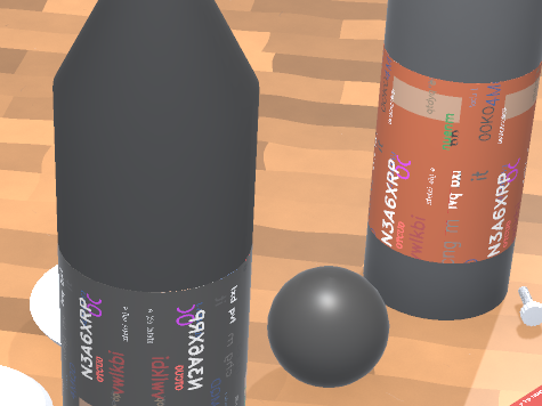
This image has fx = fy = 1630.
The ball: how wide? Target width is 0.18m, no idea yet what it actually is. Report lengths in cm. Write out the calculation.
Depth ≈ 87.6 cm
Opposite edges: (285, 369), (371, 284)
Apparent span = sqrt((371 - 285)^2 + (369 - 284)^2) = 121 px
Actual span = depth * apparent span / focal length = 87.6 * 121 / 1630 = 6.5 cm
